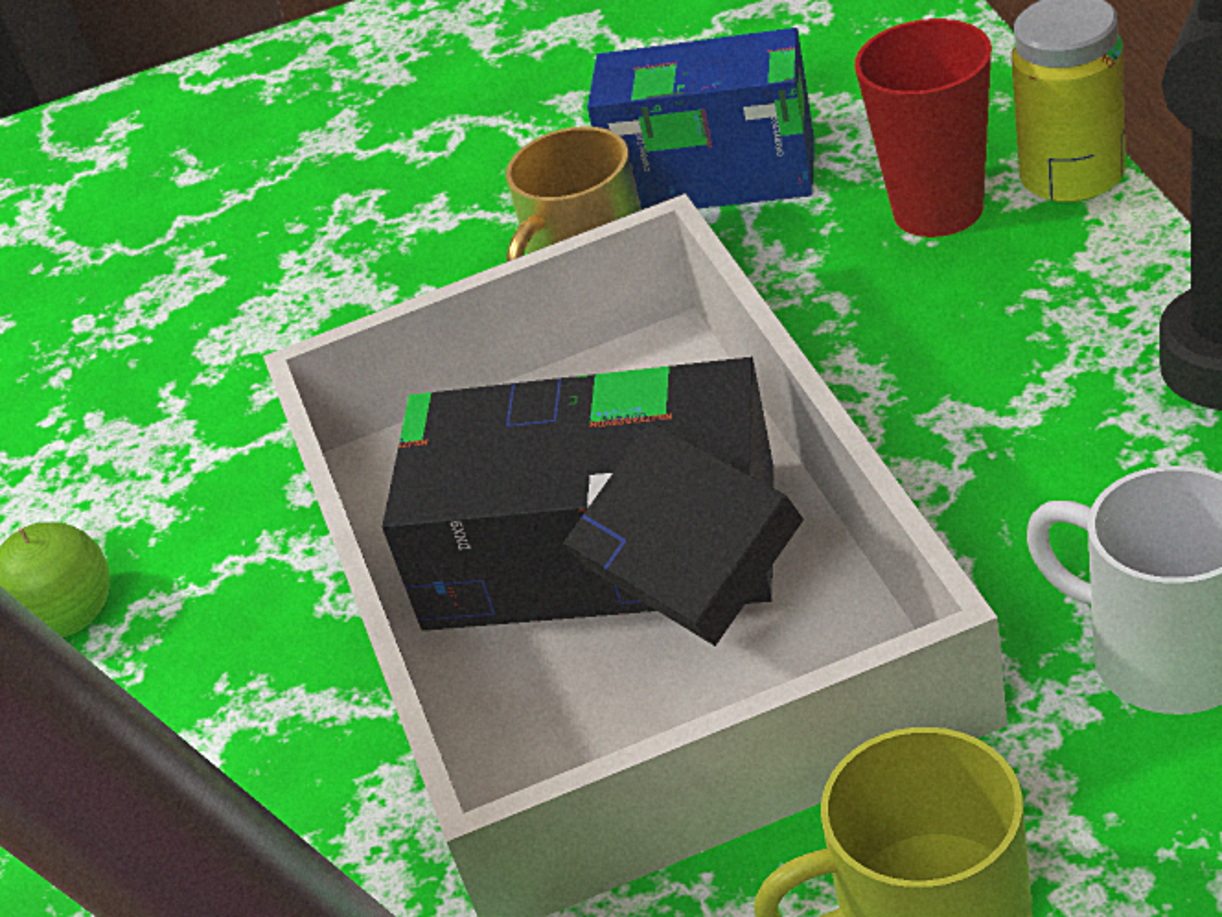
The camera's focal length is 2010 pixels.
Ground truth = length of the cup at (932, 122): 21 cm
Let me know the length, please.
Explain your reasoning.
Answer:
Physical size ~ 21.0 cm (your figure)
No estimate is needed, so the answer is 21.0 cm.
